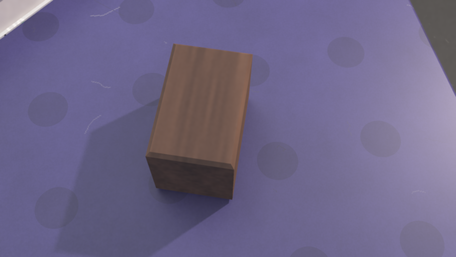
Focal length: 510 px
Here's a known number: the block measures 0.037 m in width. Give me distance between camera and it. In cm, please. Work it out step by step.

True size = 3.7 cm (your figure)
Edges: (156, 113), (243, 127)
Size in the image = sqrt((243 - 156)^2 + (127 - 113)^2) = 88 px
Depth = focal length * true size / size in the image = 510 * 3.7 / 88 = 21.4 cm
